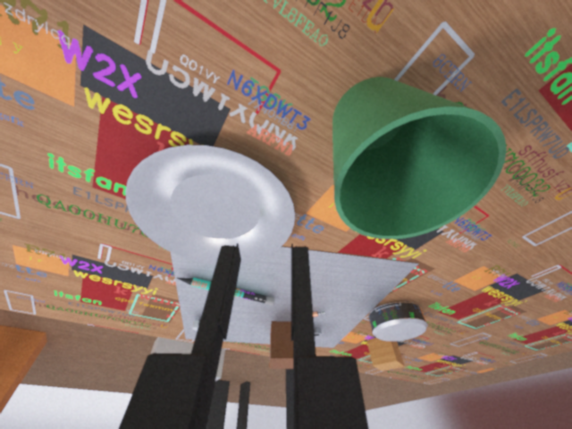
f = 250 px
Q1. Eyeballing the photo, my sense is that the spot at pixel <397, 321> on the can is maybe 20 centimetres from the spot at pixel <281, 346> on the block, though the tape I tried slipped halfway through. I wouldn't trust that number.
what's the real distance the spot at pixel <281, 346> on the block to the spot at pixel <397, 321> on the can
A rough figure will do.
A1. around 19 centimetres

